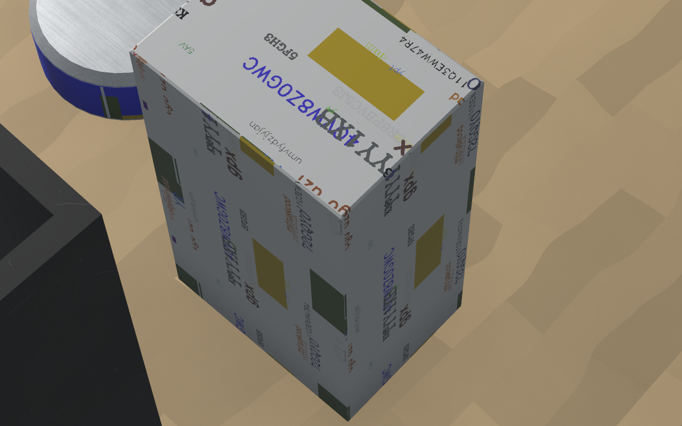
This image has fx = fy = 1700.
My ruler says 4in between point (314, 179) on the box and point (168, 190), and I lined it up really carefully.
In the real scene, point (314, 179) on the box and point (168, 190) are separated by 4in, point to point.
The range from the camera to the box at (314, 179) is 19in.
